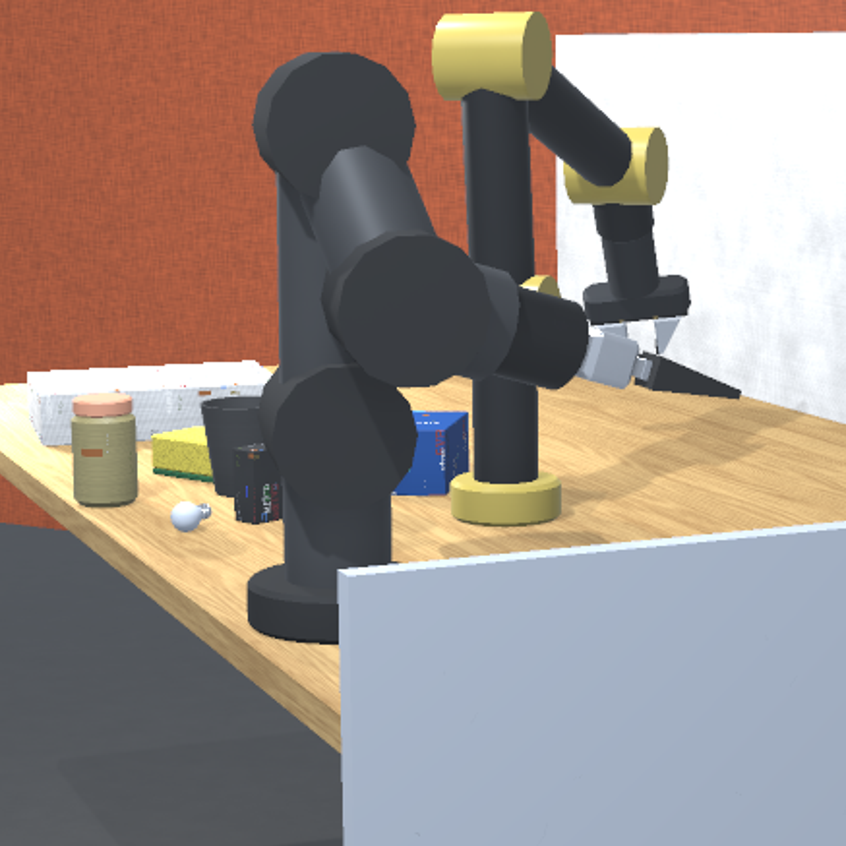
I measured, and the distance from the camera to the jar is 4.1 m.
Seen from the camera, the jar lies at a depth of 4.1 m.
